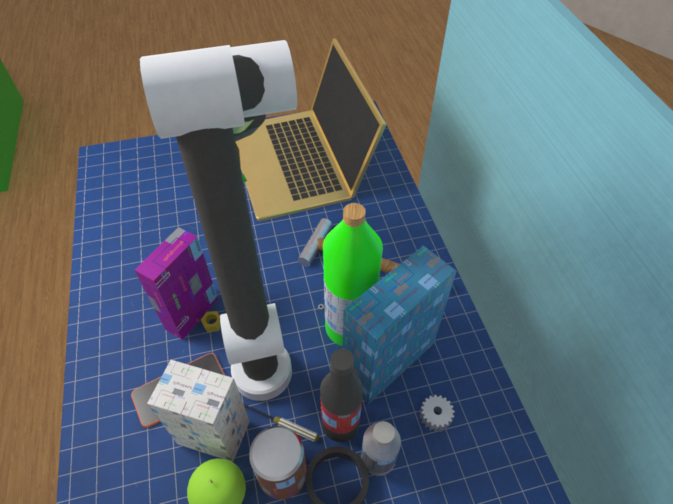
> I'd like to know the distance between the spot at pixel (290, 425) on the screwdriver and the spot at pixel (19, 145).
The distance is about 232.7 centimeters.
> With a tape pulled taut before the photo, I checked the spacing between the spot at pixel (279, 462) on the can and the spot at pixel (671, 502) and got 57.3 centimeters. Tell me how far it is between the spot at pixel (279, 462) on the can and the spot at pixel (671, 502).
Straight line: 57.3 centimeters.
